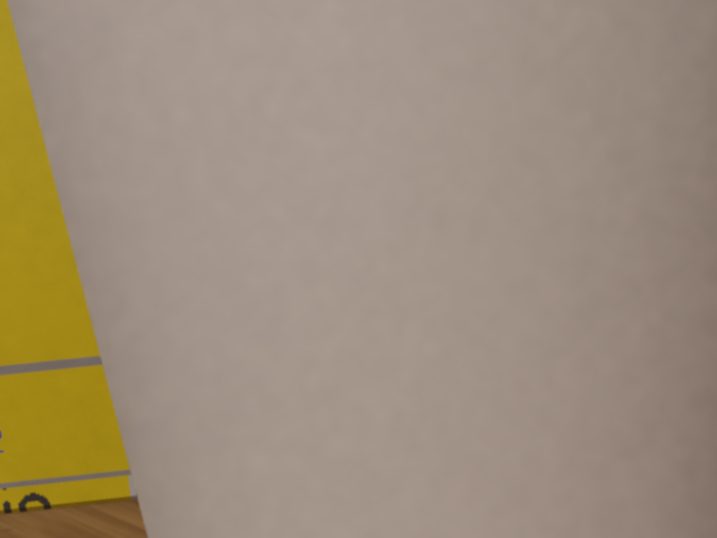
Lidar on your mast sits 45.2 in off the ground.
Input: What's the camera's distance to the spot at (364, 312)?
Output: 6.1 in.
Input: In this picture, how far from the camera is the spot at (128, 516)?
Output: 9.3 in.
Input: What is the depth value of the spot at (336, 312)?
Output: 6.2 in.
